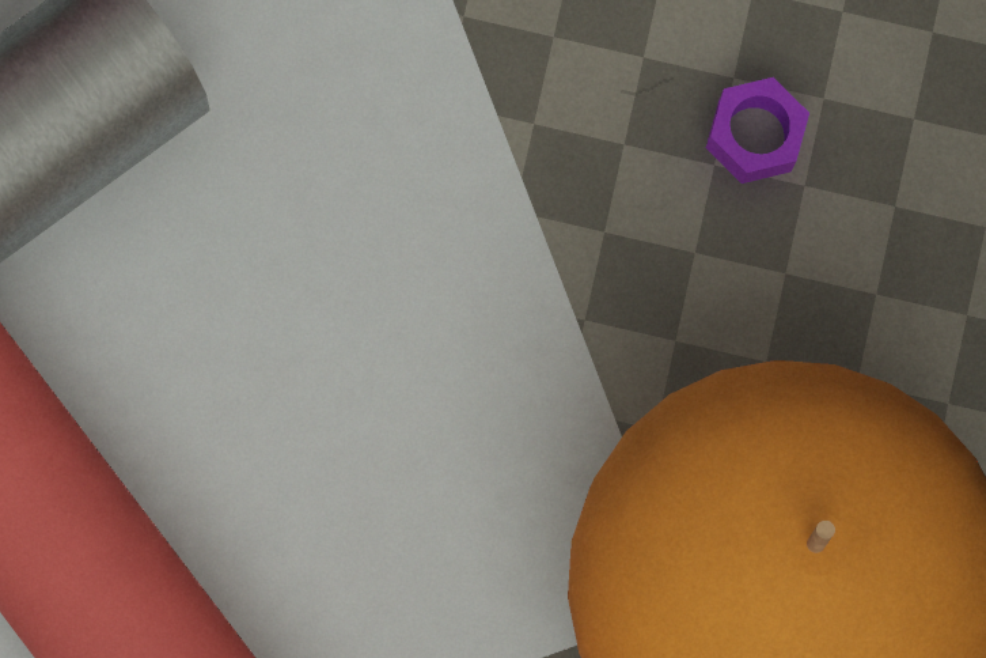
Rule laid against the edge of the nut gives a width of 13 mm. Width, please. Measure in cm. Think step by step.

Physical size = 1.3 cm (given)
There's nothing to calculate: the width is 1.3 cm.
